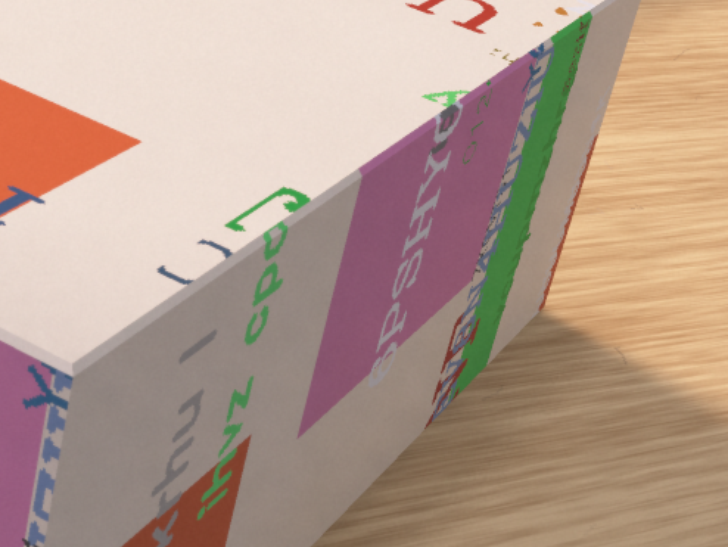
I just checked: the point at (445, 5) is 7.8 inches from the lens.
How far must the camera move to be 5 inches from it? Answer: 2.8 inches
